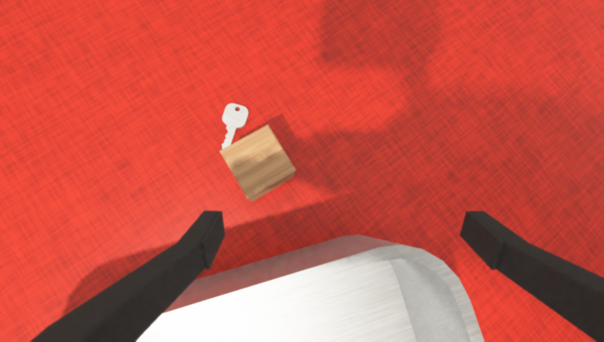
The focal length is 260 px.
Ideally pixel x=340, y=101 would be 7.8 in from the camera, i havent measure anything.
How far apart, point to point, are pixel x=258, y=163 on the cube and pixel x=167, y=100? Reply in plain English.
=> Around 4.1 in.
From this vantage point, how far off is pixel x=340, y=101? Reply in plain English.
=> Looks like 9 in.
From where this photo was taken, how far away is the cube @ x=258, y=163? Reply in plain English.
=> About 6.9 in.
